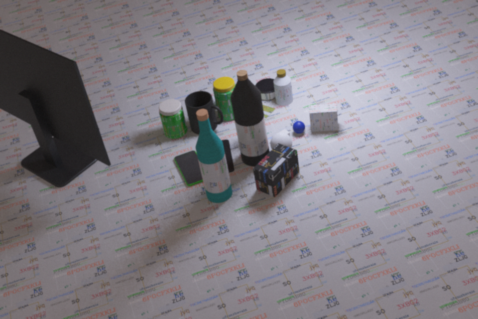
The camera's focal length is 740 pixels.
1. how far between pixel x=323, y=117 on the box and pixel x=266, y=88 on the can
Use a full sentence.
In the real scene, pixel x=323, y=117 on the box and pixel x=266, y=88 on the can are separated by 0.27 m, point to point.
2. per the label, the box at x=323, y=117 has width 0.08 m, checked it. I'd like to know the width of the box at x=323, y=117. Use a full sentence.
The width of the box at x=323, y=117 is 0.08 m.
